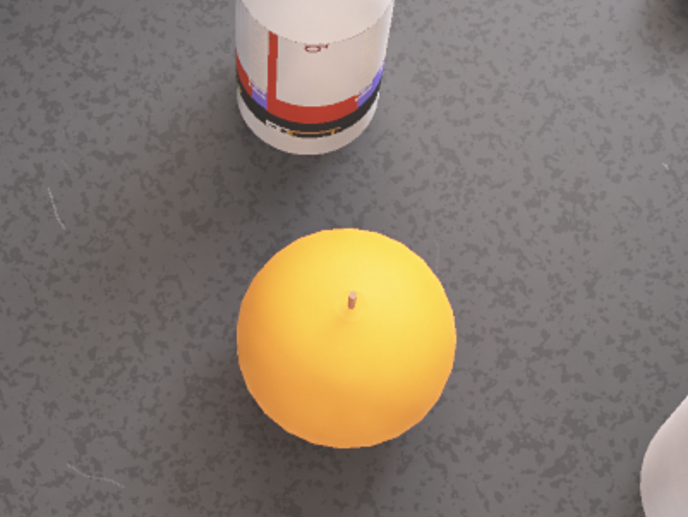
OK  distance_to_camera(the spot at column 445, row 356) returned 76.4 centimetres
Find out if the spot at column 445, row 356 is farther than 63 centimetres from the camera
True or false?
true
